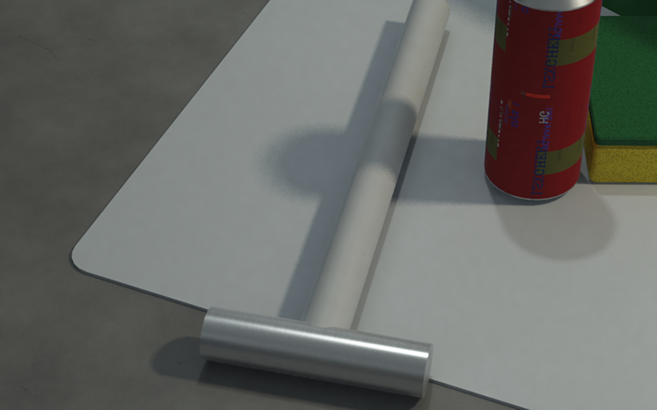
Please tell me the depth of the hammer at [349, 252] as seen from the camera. 818 mm
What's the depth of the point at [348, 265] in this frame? 812 mm
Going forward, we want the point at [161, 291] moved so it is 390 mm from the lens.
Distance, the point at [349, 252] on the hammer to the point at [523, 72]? 128 mm
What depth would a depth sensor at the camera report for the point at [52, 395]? 784 mm
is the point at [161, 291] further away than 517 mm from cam yes
